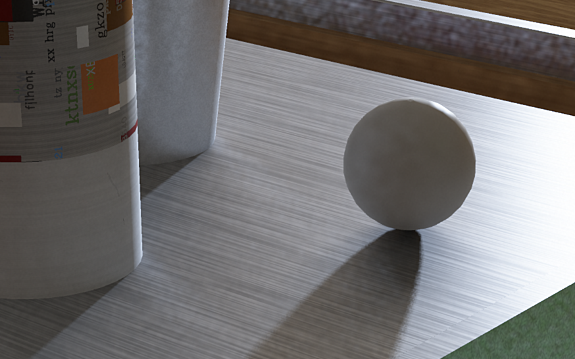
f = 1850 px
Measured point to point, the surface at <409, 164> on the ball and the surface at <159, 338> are 96 mm apart.
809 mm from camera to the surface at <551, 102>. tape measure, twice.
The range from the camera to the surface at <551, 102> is 809 mm.
